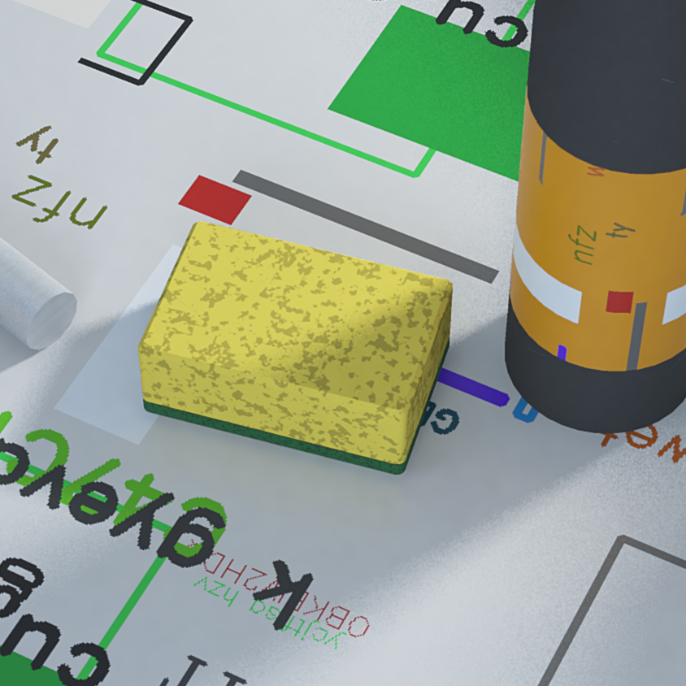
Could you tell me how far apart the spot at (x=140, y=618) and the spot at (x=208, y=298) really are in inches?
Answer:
Around 5 inches
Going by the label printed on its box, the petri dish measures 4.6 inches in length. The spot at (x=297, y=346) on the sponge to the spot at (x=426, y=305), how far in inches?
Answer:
Around 2.1 inches
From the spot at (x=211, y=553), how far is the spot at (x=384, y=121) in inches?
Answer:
Around 9 inches
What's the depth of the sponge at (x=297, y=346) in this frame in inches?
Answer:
Around 37.1 inches
